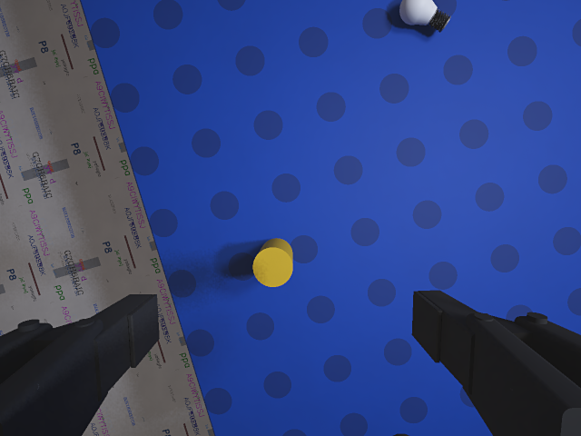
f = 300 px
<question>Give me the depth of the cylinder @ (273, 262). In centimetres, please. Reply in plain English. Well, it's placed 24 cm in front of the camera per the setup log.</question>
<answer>24 cm, going by the figure you gave.</answer>
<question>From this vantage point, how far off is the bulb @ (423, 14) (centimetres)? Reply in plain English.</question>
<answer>The depth is 26.8 cm.</answer>
